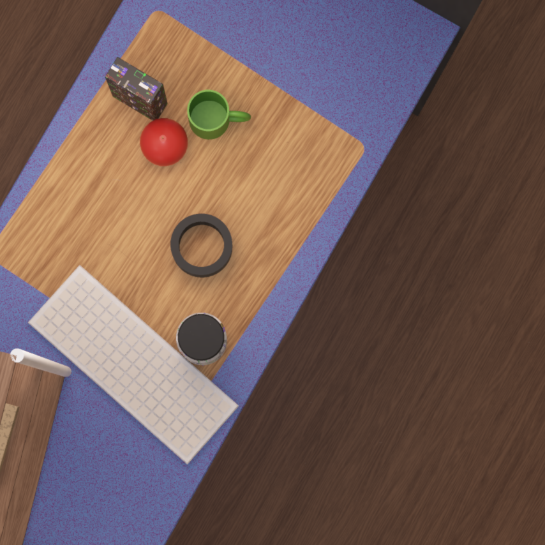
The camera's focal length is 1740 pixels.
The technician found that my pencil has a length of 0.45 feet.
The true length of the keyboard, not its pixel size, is 1 foot.
